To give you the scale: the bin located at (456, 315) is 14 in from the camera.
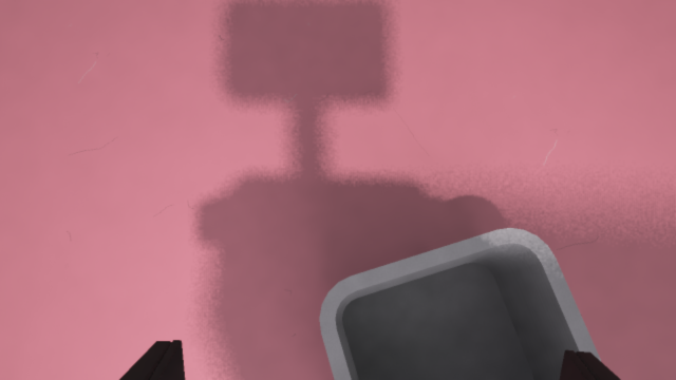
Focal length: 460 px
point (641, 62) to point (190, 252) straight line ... 17 in
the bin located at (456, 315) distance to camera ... 14 in
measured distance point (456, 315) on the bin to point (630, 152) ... 8 in
